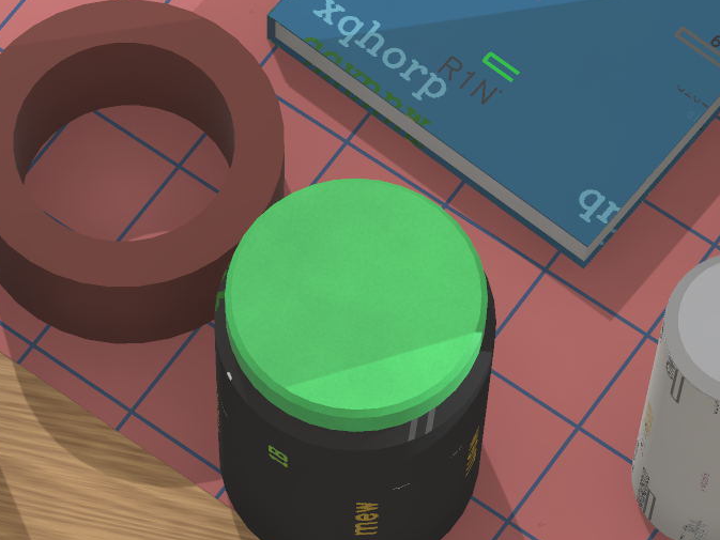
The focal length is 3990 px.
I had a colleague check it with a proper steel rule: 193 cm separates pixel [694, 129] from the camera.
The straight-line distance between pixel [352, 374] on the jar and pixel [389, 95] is 27 cm.
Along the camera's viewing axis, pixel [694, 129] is 193 cm out.
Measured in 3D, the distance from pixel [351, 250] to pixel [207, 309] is 19 cm.
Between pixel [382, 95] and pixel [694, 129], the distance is 15 cm.
